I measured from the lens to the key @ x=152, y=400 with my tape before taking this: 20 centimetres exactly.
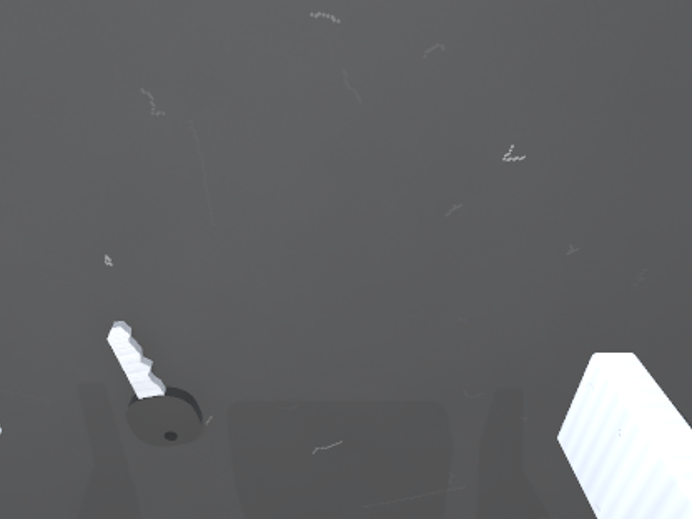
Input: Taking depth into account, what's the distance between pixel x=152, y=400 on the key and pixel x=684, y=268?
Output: I get 19 centimetres.
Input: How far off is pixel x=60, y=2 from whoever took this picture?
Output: That's 13 centimetres.
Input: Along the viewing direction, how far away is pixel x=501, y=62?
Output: 15 centimetres.
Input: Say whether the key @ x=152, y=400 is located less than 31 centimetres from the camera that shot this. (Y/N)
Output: Y
